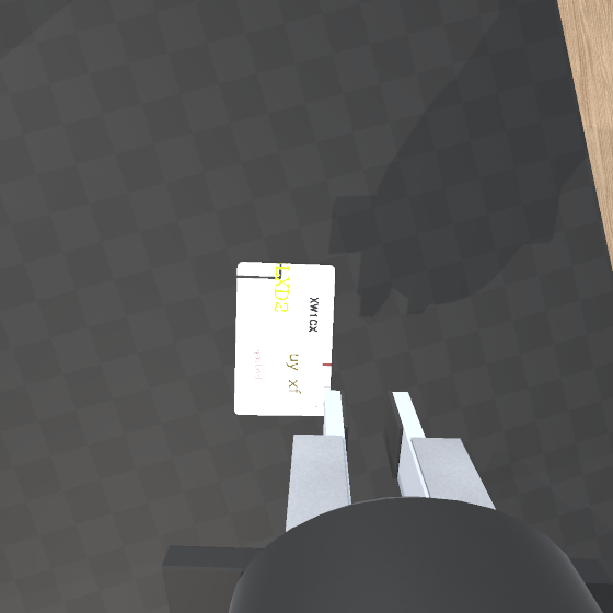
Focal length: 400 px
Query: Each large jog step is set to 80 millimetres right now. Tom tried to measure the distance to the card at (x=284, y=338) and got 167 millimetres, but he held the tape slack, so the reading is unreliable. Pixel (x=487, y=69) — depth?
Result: 217 millimetres.
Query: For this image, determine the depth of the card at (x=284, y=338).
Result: 221 millimetres.
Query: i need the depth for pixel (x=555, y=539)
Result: 243 millimetres.
